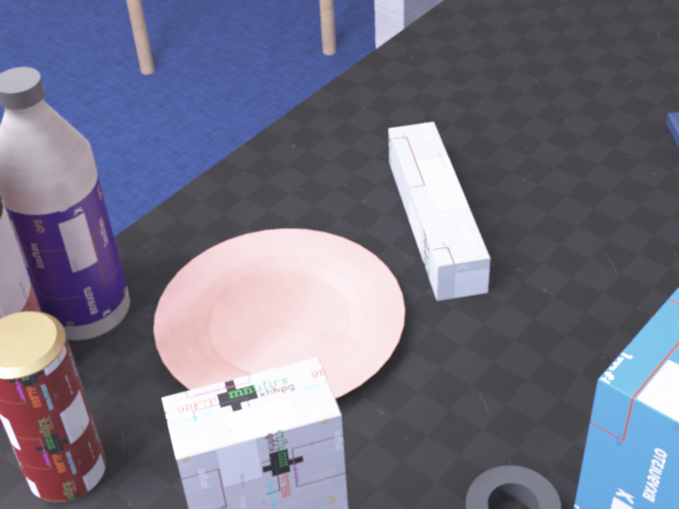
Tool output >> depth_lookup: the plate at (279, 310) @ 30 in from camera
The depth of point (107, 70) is 81.2 in.
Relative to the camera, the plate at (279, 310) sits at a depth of 30 in.
